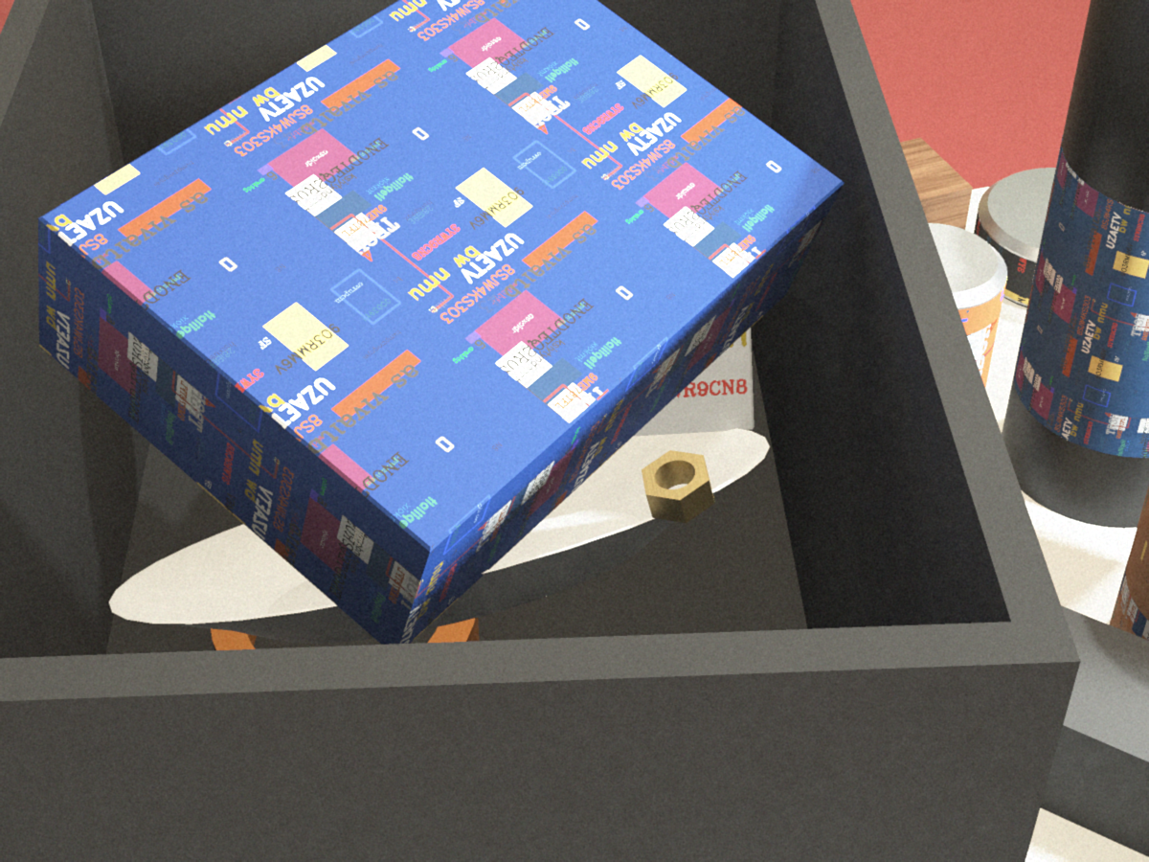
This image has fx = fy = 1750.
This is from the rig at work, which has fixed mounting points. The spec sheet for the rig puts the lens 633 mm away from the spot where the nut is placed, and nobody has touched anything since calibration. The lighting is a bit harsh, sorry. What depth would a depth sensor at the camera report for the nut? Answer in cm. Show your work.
Depth = 63.3 cm (as stated)
No estimate is needed, so the answer is 63.3 cm.
